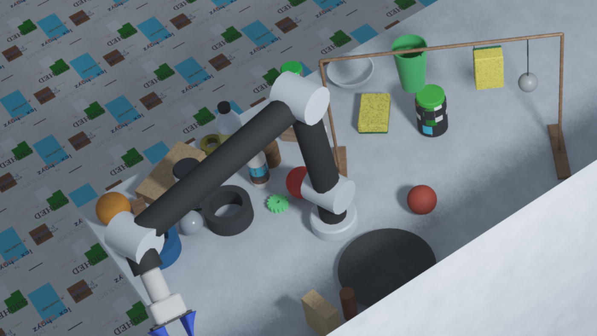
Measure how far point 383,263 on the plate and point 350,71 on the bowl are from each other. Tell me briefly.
Around 0.6 meters, point to point.

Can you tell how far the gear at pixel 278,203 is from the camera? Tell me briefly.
2.79 meters, roughly.

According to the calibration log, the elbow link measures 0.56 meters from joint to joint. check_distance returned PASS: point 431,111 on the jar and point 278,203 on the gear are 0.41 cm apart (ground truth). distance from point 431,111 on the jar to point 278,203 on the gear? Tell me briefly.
That 0.41 cm doesn't fit this picture. I'd estimate 0.41 meters.

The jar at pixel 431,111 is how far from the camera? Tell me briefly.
I'd say 2.79 meters.

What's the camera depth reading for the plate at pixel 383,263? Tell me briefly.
That's 2.65 meters.

